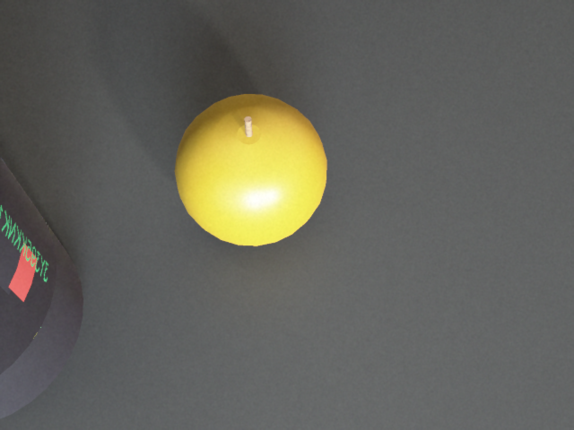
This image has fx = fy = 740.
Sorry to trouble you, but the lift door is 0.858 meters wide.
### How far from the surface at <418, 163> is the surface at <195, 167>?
0.107 meters

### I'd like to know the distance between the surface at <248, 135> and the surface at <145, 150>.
0.079 meters

